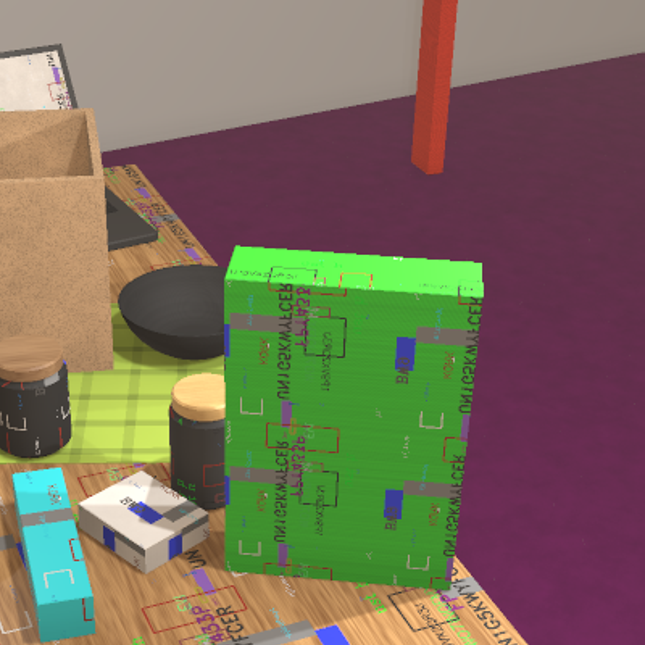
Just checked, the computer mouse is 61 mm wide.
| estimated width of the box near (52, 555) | 46 mm |
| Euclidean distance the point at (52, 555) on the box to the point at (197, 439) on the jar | 168 mm |
